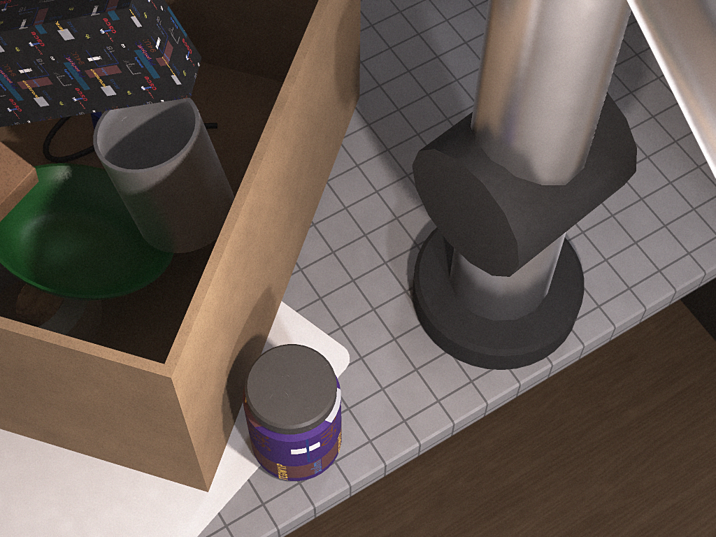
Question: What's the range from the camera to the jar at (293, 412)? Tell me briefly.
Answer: Maybe 849 mm.

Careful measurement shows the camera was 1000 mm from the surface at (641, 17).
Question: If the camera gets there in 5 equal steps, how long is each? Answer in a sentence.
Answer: That comes to 200 mm.

